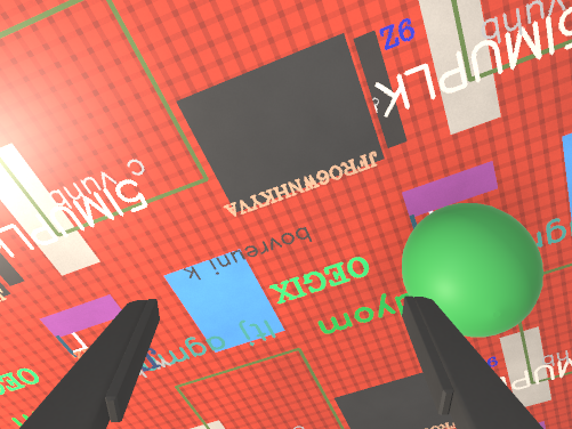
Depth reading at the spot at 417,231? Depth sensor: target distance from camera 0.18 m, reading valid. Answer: 0.18 m.
